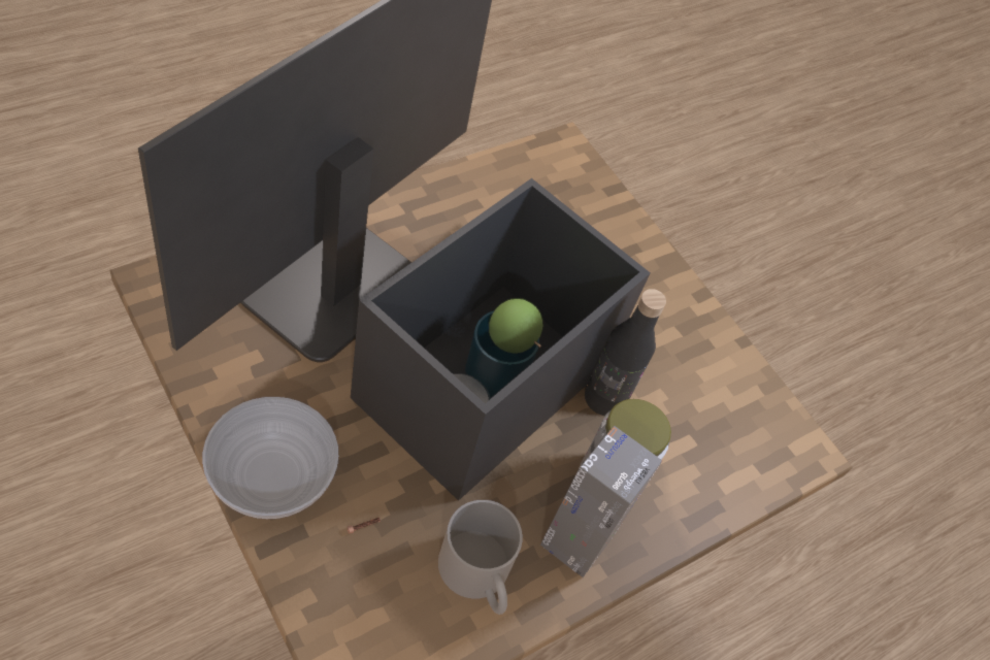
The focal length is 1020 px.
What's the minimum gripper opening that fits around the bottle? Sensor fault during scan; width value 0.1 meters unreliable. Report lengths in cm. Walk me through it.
Distance from the camera ≈ 127.9 cm
Edges: (607, 342), (649, 362)
Apparent size = √((649 - 607)² + (362 - 342)²) = 47 px
Physical size = distance from the camera × apparent size / focal length = 127.9 × 47 / 1020 = 5.9 cm
